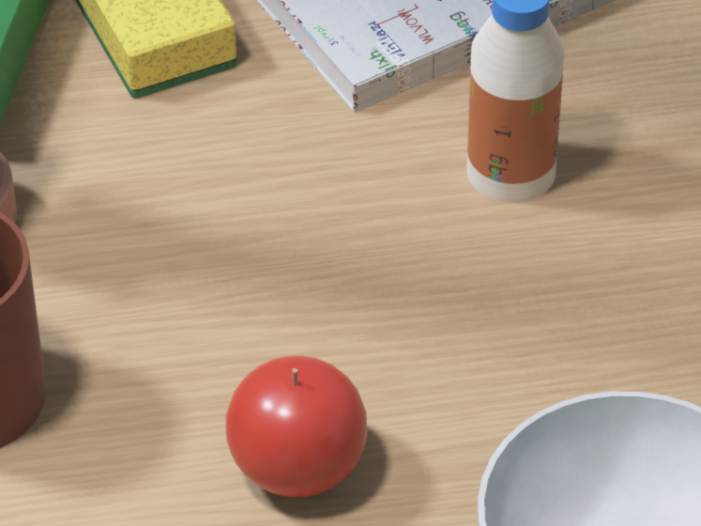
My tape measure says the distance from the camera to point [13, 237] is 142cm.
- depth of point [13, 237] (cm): 142
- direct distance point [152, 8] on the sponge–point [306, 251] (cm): 18
